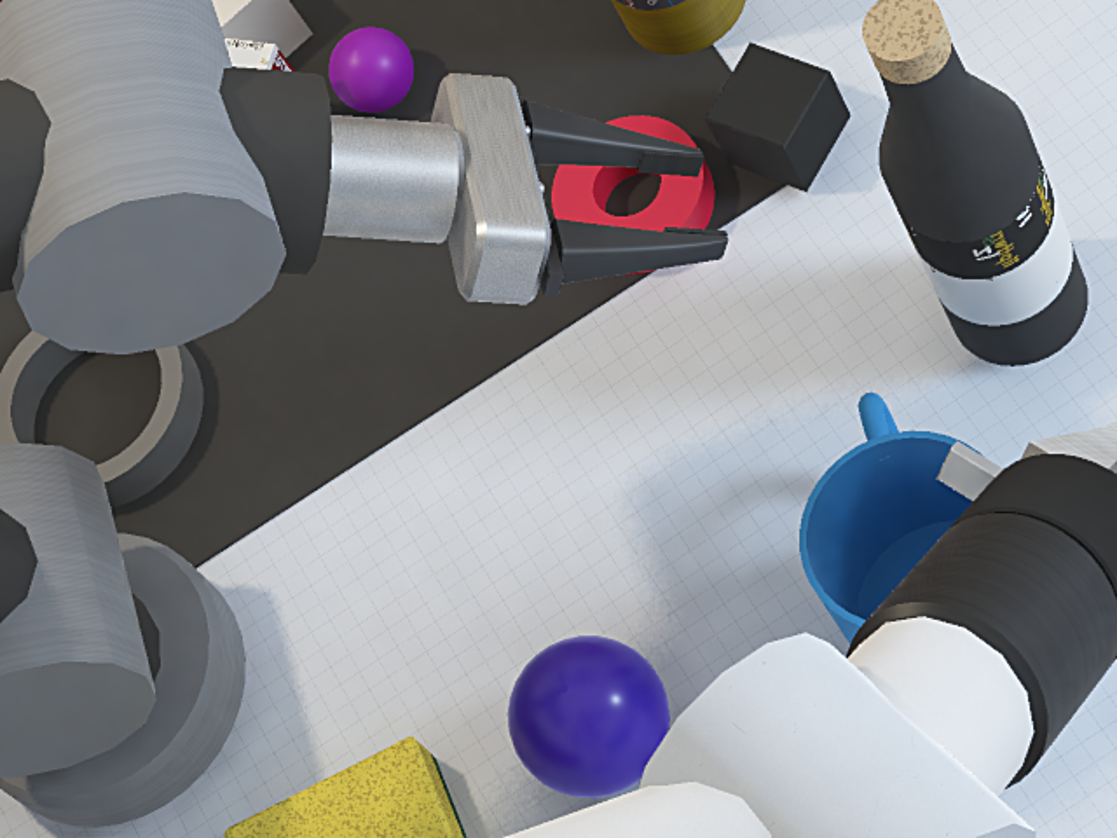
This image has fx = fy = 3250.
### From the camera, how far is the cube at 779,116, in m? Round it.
1.4m

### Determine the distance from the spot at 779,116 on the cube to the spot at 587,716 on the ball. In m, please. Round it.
0.3m

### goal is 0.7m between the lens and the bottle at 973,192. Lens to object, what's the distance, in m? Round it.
1.3m

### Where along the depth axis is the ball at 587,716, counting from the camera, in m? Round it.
1.3m

